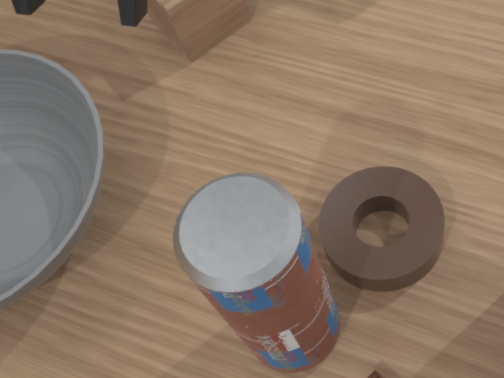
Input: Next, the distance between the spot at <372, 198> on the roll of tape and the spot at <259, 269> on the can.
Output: 15.2 cm
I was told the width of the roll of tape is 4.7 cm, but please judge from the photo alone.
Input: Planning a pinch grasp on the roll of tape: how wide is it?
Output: I'd estimate 7 cm.
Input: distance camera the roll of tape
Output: Roughly 41.3 cm.
